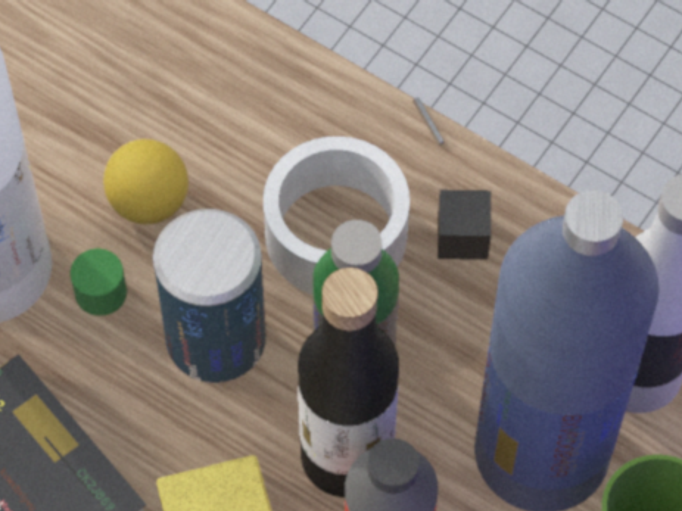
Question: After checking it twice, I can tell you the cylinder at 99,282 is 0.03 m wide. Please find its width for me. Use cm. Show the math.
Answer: Physical span = 3.0 cm (given)
There's nothing to calculate: the width is 3.0 cm.
